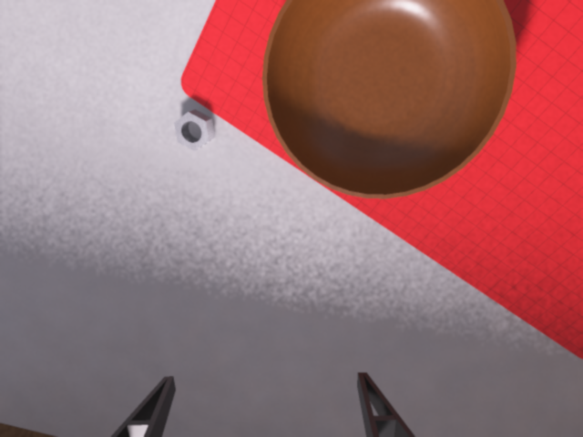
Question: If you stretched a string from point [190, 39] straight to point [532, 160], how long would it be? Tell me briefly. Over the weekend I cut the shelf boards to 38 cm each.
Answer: About 25.6 cm apart.

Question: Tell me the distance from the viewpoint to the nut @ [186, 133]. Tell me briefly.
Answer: It's 30.6 cm away.

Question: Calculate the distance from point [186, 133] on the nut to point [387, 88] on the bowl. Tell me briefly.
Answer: My estimate is 15.4 cm.

